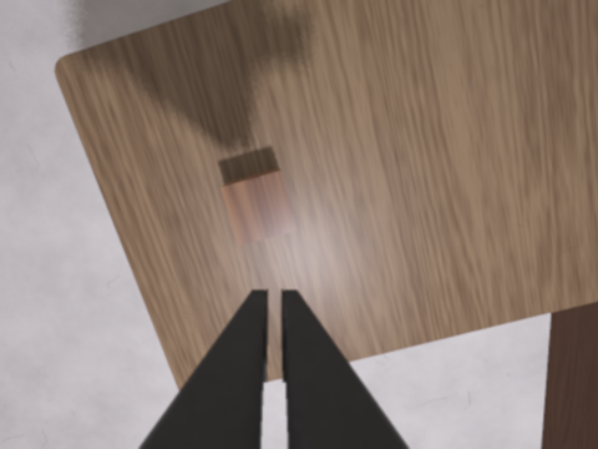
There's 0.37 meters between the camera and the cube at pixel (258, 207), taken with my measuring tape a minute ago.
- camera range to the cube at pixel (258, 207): 0.37 meters
